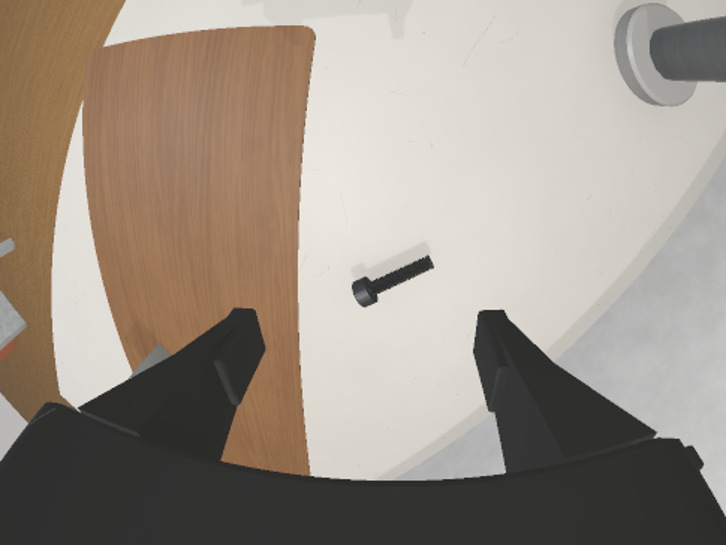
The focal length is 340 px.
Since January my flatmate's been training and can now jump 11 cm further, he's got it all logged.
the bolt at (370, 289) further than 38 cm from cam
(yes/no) No.
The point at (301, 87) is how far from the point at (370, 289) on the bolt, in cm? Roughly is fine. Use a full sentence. A string stretched from the point at (370, 289) on the bolt to the point at (301, 87) would measure 16 cm.
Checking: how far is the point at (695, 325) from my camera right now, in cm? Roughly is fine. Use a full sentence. Measured from the camera, the point at (695, 325) is 28 cm away.
